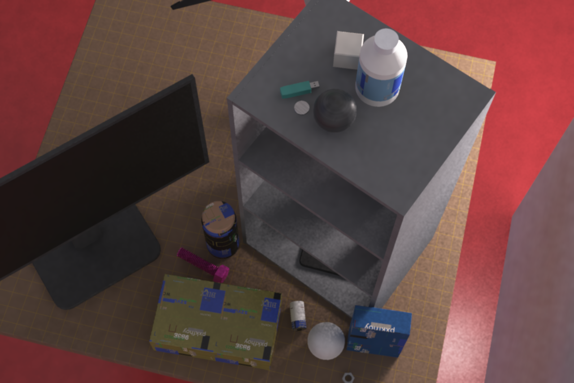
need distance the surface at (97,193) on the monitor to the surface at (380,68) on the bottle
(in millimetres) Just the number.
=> 633
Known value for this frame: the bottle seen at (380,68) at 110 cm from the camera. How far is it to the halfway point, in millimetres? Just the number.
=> 550
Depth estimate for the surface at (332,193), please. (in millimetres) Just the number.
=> 1323
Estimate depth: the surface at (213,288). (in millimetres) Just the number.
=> 1578
